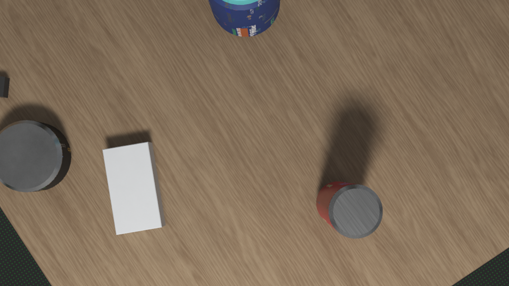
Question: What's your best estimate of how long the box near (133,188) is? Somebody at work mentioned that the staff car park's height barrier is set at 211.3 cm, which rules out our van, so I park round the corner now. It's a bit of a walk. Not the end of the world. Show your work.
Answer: Distance from the camera ≈ 58.5 cm
Edges: (127, 145), (141, 230)
Size in the image = √((141 - 127)² + (230 - 145)²) = 86 px
Focal length ≈ 490 px
Real size = distance from the camera × size in the image / focal length = 58.5 × 86 / 490 = 10.3 cm
